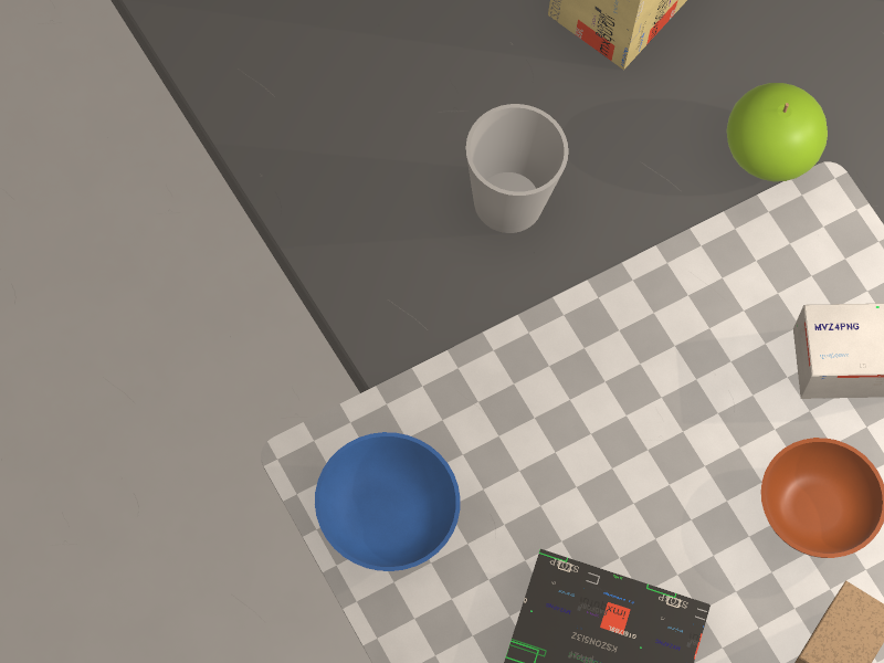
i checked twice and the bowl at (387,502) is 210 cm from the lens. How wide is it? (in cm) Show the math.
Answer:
Distance from the camera = 210.0 cm (your figure)
Endpoints: (315, 501), (460, 501)
Apparent span = 460 - 315 = 145 px
Focal length ≈ 2570 px
Physical span = distance from the camera * apparent span / focal length = 210.0 * 145 / 2570 = 11.8 cm
